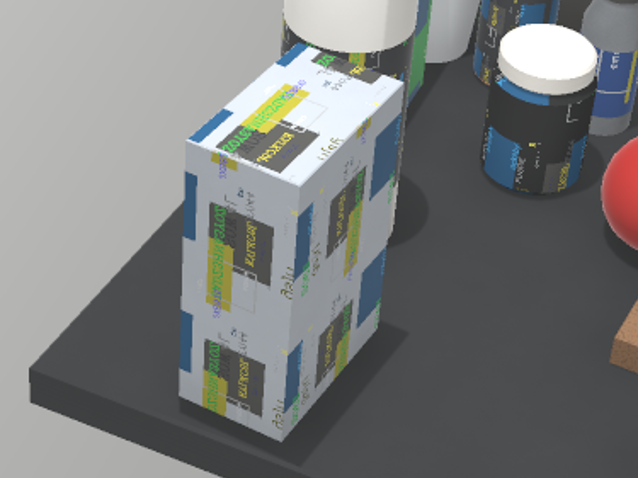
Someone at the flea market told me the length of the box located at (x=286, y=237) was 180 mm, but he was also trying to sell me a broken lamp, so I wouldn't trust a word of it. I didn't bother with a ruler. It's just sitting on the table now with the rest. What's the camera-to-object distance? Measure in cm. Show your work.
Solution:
Physical size ~ 20.7 cm
Edges: (260, 430), (302, 45)
Size in the image = sqrt((302 - 260)**2 + (430 - 45)**2) = 387 px
Focal length ~ 1820 px
Distance = focal length * physical size / size in the image = 1820 * 20.7 / 387 = 97.3 cm
